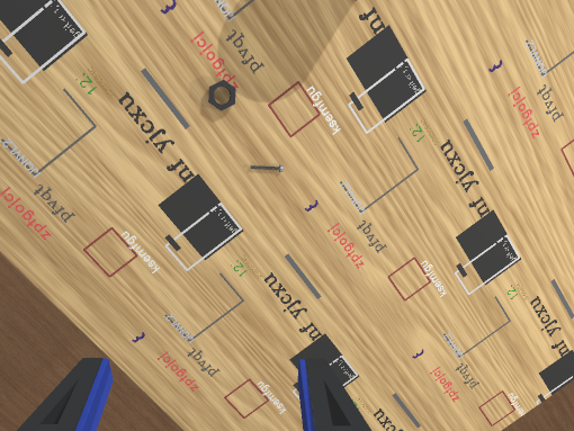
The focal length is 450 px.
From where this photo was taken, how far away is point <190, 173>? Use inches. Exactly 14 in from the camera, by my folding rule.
It's 14 in.
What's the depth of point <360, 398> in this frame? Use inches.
The depth is 17.5 in.
